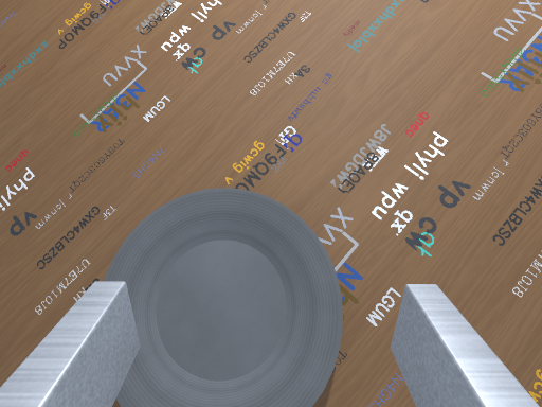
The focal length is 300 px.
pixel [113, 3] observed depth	11.7 inches.
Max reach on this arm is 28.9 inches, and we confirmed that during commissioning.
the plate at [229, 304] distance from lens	8.2 inches.
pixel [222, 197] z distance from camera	8.5 inches.
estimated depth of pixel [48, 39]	11.6 inches.
